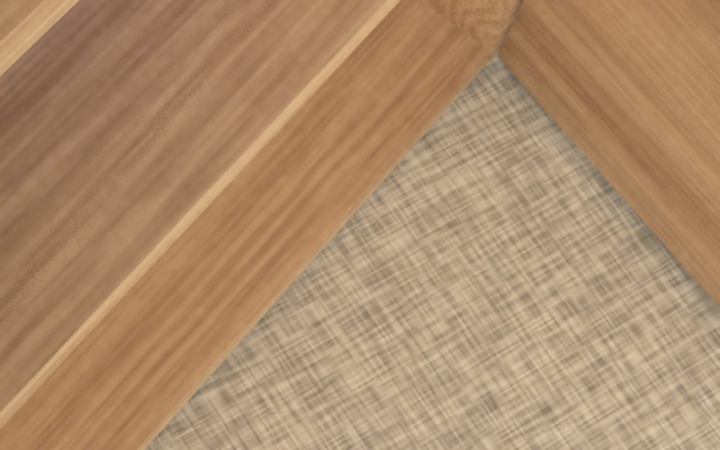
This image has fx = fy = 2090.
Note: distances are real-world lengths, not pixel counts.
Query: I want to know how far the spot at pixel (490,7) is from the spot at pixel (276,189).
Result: 11.6 centimetres.
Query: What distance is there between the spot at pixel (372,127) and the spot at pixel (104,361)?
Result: 15 centimetres.
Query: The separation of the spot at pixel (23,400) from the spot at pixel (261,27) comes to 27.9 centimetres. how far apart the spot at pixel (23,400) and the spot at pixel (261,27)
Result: 27.9 centimetres.
